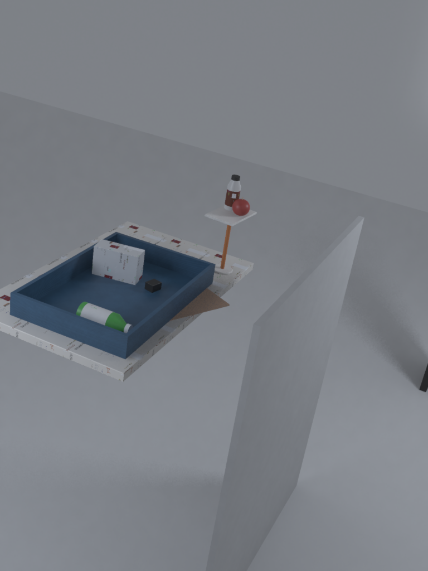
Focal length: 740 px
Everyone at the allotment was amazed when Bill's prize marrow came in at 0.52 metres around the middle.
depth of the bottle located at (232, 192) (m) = 2.6
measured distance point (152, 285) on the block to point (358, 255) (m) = 3.2
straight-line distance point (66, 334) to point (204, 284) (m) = 0.6
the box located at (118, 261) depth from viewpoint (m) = 2.5
